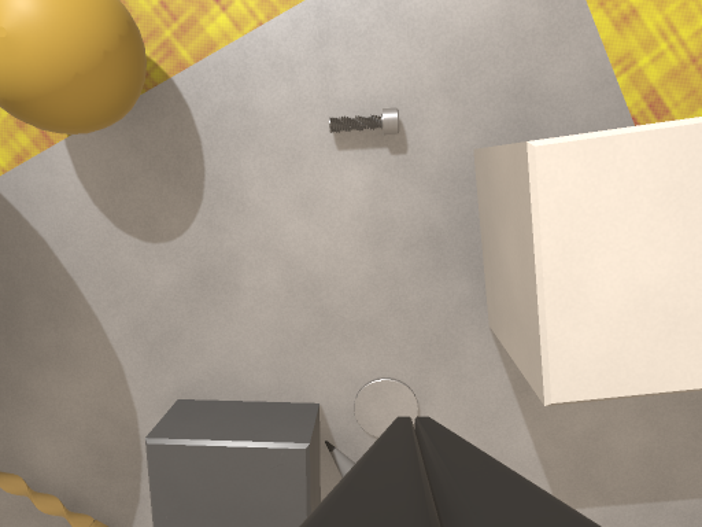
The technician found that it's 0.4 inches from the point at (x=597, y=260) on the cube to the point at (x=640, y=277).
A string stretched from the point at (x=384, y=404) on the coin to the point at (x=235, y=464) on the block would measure 2.1 inches.
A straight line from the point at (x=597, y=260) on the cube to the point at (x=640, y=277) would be 0.4 inches long.
